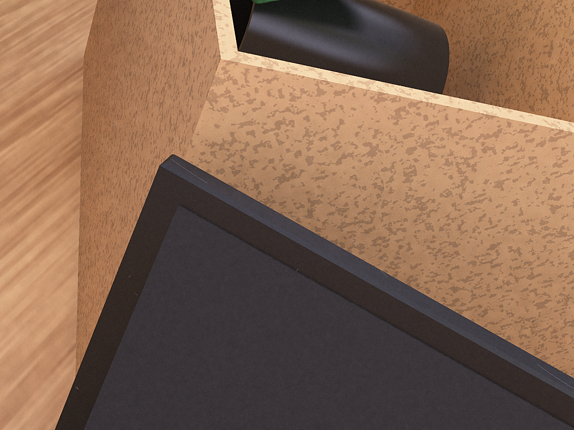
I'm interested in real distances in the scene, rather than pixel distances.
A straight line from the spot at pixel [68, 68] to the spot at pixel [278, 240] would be 0.389 meters long.
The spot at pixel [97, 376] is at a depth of 0.295 meters.
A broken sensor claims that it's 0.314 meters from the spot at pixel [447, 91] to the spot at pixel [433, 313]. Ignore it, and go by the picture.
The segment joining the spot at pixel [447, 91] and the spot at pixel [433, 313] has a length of 0.327 meters.
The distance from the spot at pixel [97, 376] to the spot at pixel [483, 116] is 0.145 meters.
